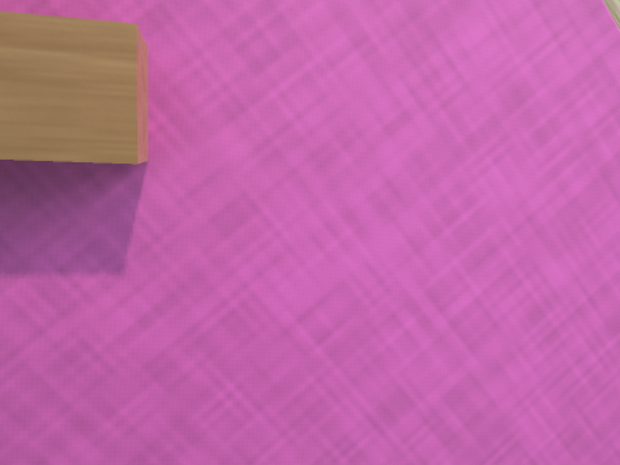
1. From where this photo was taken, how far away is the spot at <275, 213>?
20.1 cm
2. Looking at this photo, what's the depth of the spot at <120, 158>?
15.7 cm
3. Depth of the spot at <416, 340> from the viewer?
21.5 cm
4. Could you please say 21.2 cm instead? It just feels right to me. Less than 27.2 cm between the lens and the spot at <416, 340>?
Yes
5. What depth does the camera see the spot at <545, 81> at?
21.1 cm
